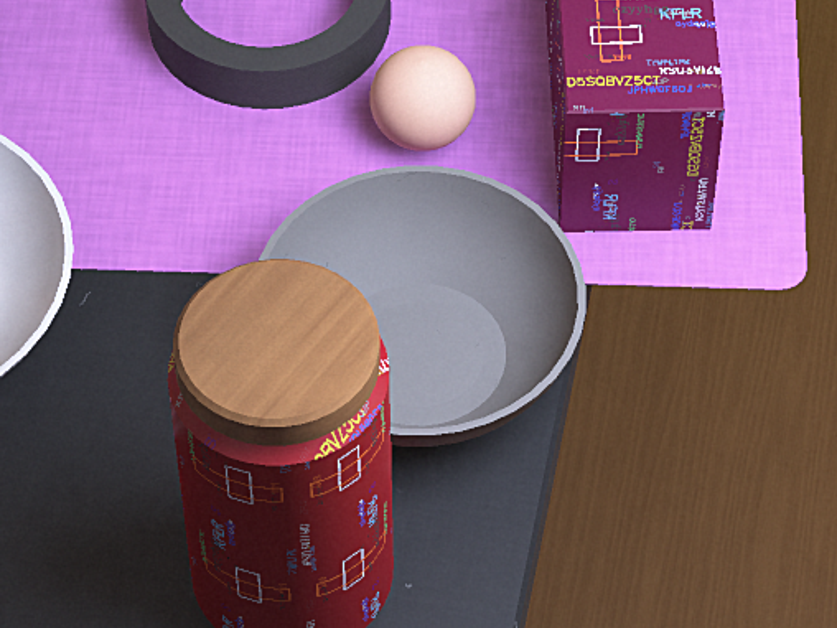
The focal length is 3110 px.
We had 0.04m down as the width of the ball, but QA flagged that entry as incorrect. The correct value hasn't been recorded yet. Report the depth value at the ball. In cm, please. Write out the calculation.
Physical size ~ 4.1 cm
Edges: (385, 60), (458, 134)
Apparent size = sqrt((458 - 385)**2 + (134 - 60)**2) = 104 px
Depth = focal length * physical size / apparent size = 3110 * 4.1 / 104 = 122.6 cm
